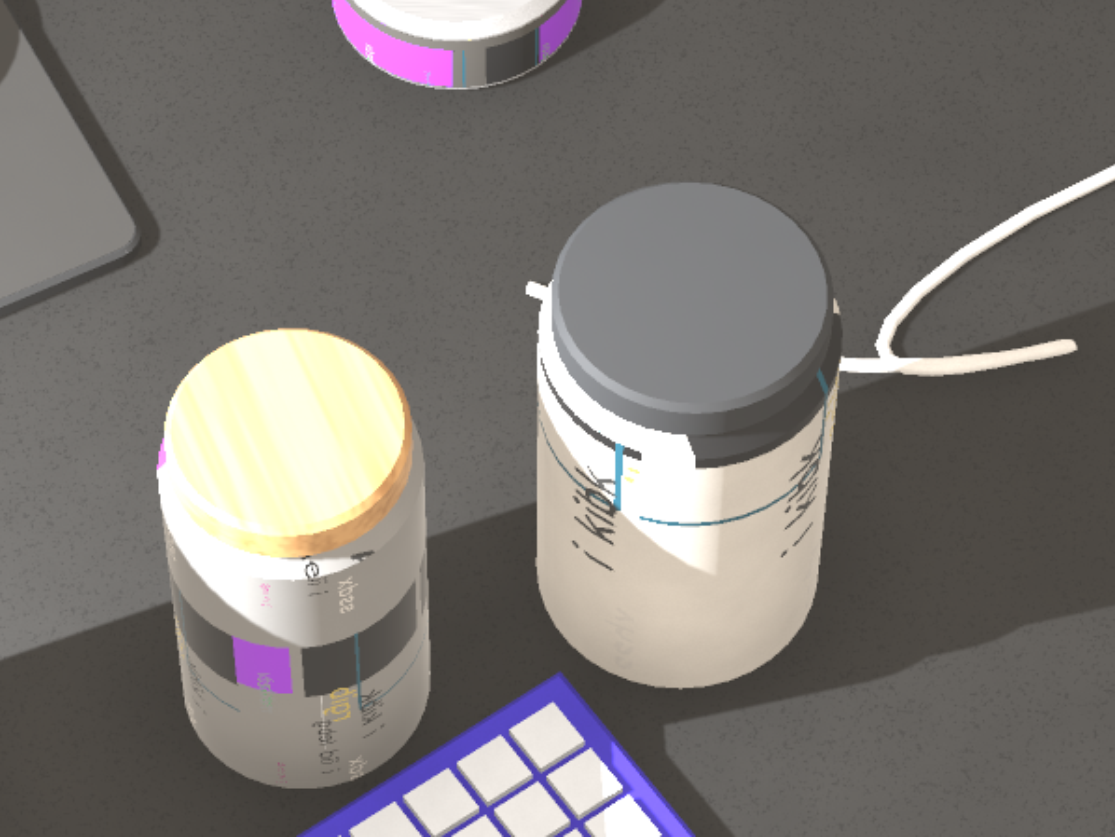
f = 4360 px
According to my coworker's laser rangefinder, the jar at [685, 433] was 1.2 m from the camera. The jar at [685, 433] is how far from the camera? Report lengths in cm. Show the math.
Depth = 120.0 cm (from the question)
There's nothing to calculate: the depth is 120.0 cm.
